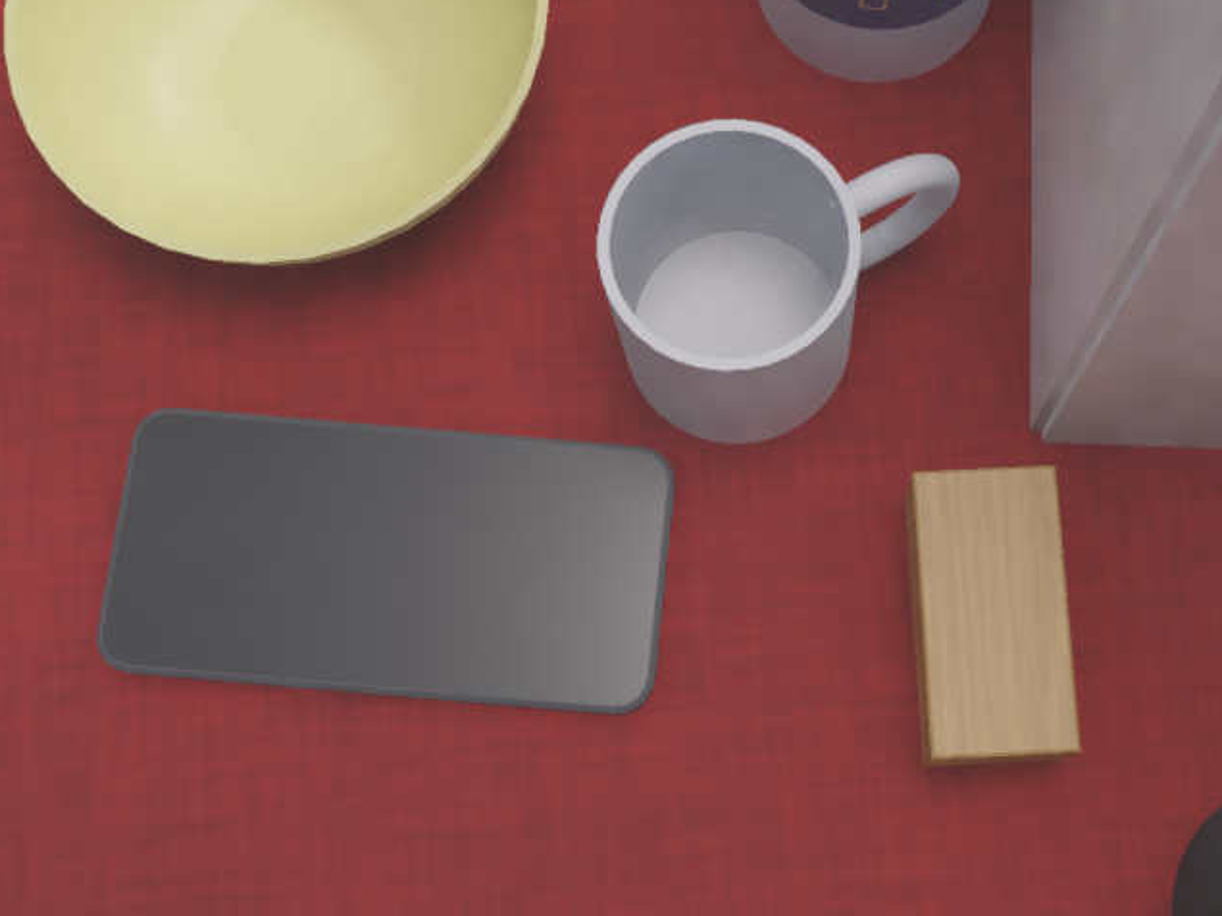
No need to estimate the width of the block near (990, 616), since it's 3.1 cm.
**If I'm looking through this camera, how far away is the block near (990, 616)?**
Approx. 39.3 cm

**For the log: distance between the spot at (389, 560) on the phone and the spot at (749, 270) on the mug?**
Approx. 10.1 cm

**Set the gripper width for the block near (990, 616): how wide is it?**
3.1 cm

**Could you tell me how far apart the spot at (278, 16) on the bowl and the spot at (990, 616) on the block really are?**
Approx. 21.6 cm

